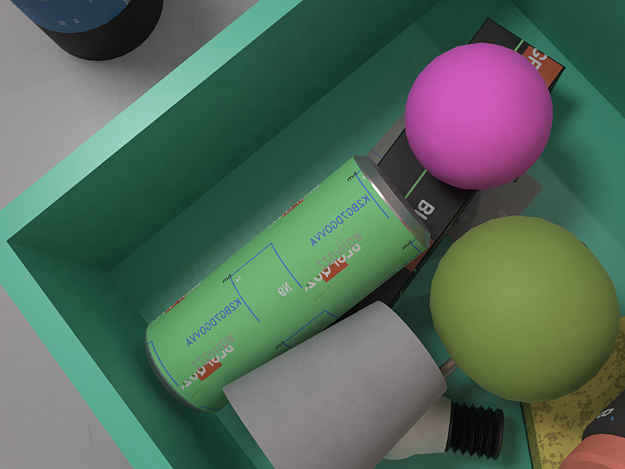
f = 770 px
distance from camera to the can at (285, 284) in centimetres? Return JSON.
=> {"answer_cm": 32.7}
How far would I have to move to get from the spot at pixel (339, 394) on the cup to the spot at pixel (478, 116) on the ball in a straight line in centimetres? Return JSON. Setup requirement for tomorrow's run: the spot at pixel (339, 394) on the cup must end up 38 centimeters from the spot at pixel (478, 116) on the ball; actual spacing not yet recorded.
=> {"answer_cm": 12.8}
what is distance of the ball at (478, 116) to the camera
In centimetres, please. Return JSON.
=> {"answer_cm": 32}
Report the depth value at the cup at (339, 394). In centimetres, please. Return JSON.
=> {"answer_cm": 30.5}
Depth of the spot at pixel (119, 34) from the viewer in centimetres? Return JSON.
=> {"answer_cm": 43.7}
